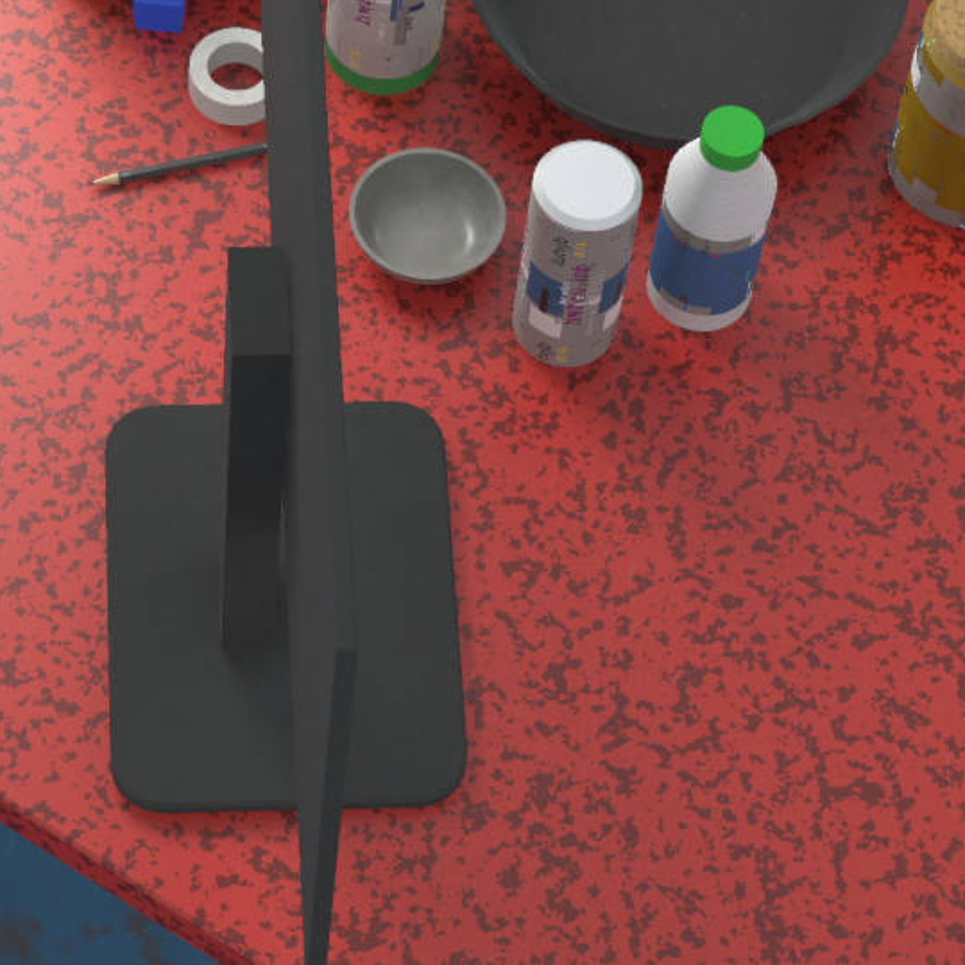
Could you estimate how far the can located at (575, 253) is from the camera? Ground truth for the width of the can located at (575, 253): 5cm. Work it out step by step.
Physical size ≈ 5.0 cm (given)
Endpoints: (523, 246), (627, 261)
Size in the image = √((627 - 523)² + (261 - 246)²) = 105 px
Focal length ≈ 3880 px
Distance from the camera = focal length × physical size / size in the image = 3880 × 5.0 / 105 = 184.8 cm
